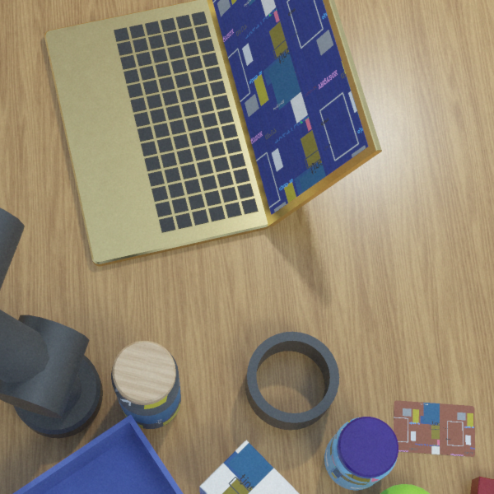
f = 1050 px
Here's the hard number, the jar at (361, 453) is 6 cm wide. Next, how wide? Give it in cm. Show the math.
Physical span = 6.0 cm (given)
Answer: 6.0 cm
